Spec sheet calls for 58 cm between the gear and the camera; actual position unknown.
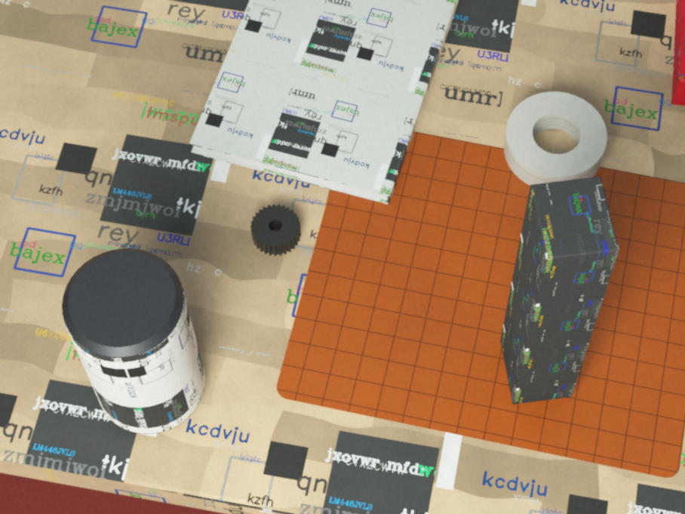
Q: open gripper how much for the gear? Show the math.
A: Depth ~ 92.6 cm
Endpoints: (251, 233), (300, 226)
Size in pixels = sqrt((300 - 251)**2 + (233 - 226)**2) = 49 px
Focal length ~ 1440 px
Real size = depth * size in pixels / focal length = 92.6 * 49 / 1440 = 3.2 cm
